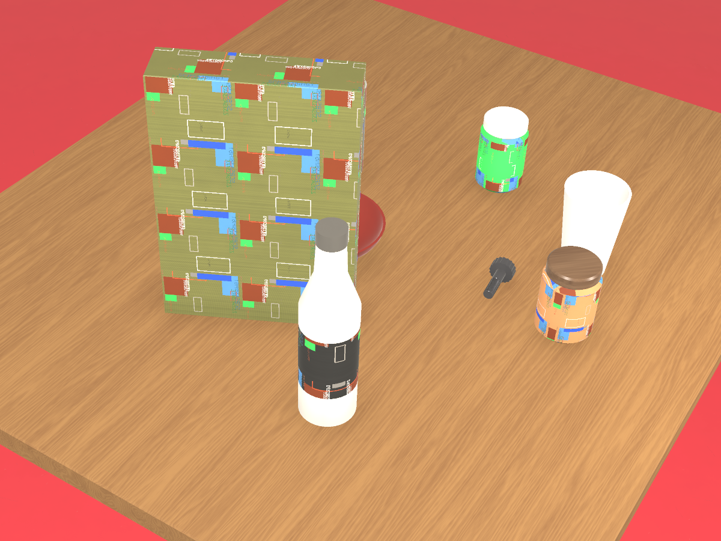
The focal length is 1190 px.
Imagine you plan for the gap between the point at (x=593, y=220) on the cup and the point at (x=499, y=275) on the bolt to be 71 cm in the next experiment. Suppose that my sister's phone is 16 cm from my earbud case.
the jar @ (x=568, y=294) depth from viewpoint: 125 cm
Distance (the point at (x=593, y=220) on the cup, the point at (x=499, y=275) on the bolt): 12 cm
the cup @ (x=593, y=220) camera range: 132 cm
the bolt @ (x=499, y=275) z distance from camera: 135 cm
